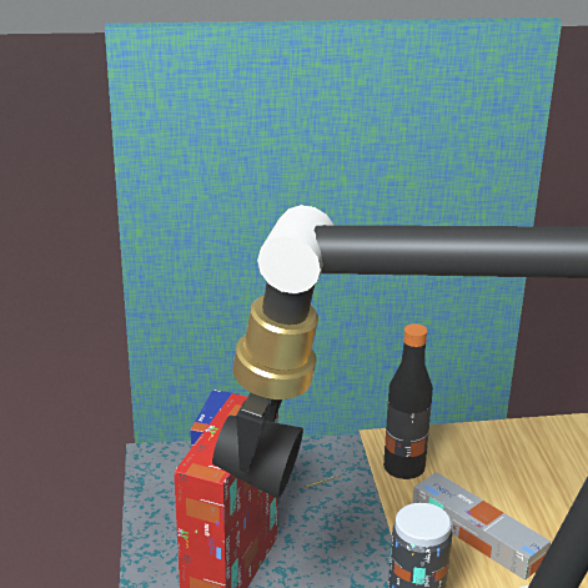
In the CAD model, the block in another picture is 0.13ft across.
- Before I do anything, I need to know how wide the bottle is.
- 0.2ft.
